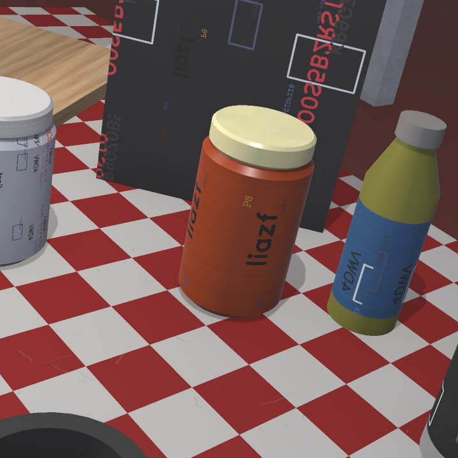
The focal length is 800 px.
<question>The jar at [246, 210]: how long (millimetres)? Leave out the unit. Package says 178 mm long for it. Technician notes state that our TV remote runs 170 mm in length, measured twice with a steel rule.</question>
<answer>178</answer>
